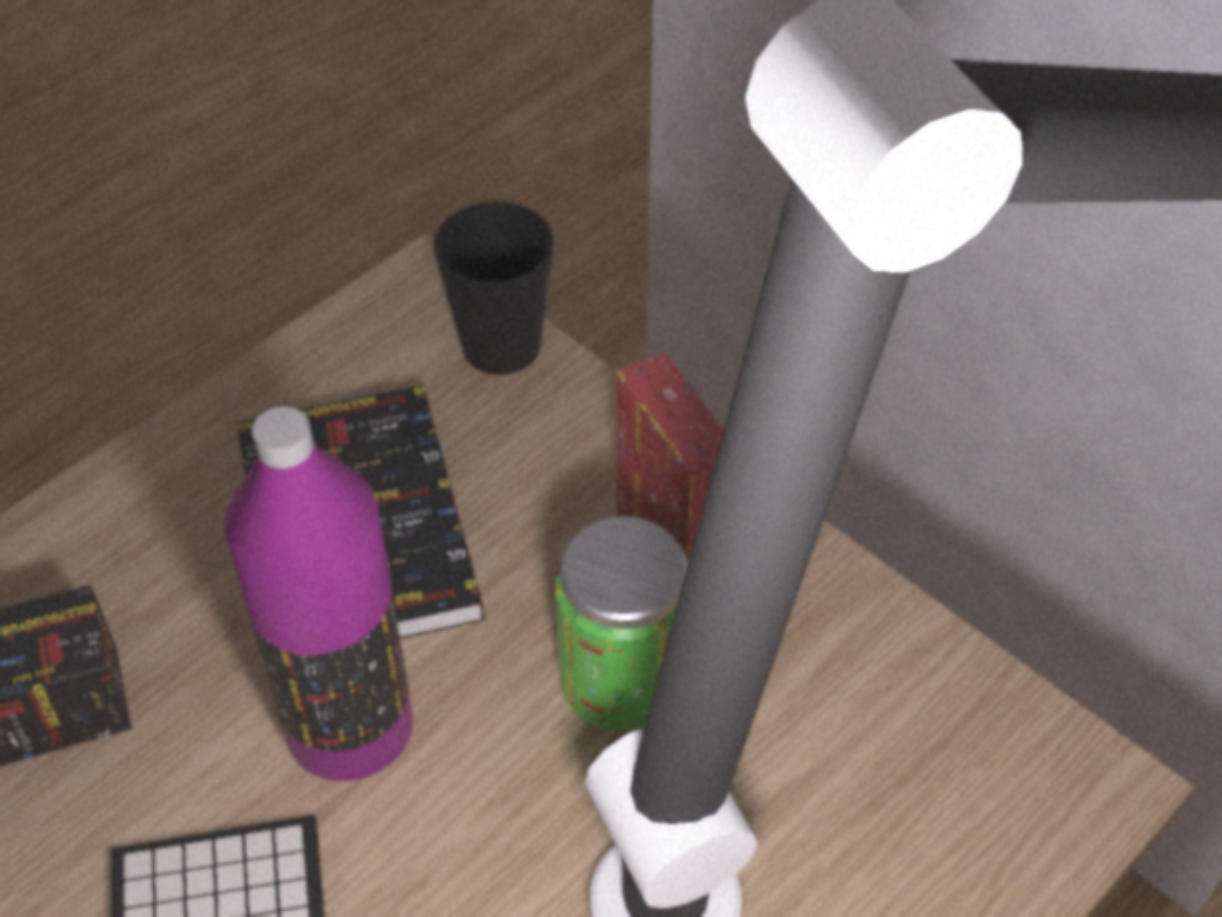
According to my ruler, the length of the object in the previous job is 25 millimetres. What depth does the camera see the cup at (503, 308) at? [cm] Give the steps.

Real size ≈ 13.5 cm
Opposite edges: (493, 201), (493, 373)
Size in the image = 373 − 201 = 172 px
Focal length ≈ 1720 px
Distance from the camera = focal length × real size / size in the image = 1720 × 13.5 / 172 = 135.0 cm
